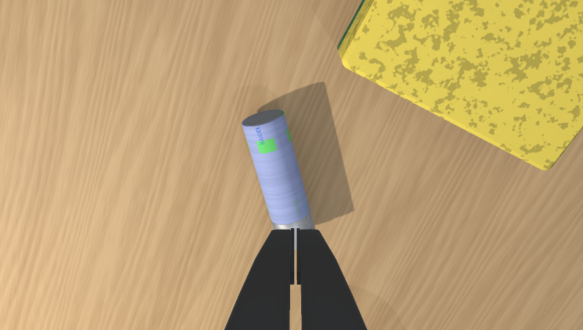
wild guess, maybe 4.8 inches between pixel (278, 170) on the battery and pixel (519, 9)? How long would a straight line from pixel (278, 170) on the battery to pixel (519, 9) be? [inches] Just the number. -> 4.9
